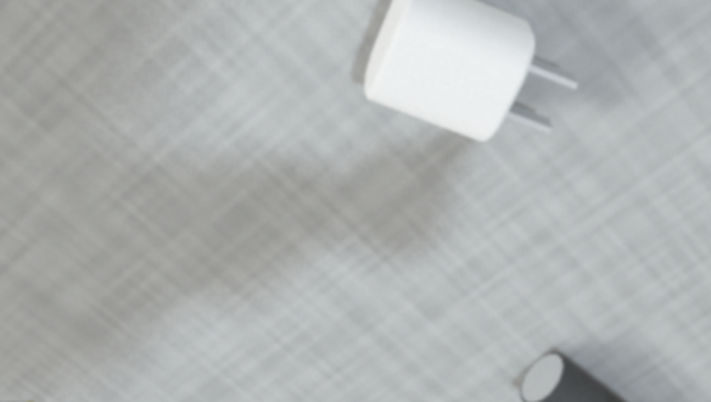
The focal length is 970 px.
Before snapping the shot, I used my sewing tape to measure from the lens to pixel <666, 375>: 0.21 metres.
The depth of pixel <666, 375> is 0.21 metres.
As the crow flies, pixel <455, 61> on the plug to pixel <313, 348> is 0.079 metres.
